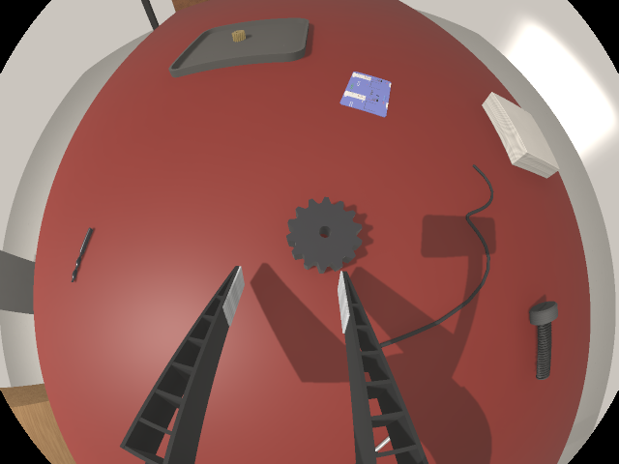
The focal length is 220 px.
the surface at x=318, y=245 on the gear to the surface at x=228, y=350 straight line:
10 centimetres
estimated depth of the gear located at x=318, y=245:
14 centimetres
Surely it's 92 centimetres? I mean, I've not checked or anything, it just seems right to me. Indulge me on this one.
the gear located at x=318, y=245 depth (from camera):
14 centimetres
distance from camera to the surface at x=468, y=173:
19 centimetres
